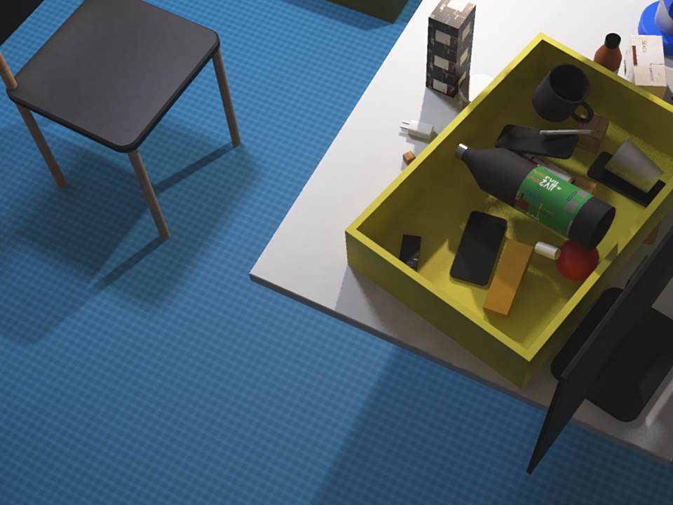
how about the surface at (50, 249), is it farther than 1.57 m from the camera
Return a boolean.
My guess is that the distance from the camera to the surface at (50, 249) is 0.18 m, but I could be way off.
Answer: True.
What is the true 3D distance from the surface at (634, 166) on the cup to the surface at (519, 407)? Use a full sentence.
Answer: The segment joining the surface at (634, 166) on the cup and the surface at (519, 407) has a length of 0.89 m.
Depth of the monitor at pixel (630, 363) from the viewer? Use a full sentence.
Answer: The camera sees the monitor at pixel (630, 363) at a depth of 1.73 m.
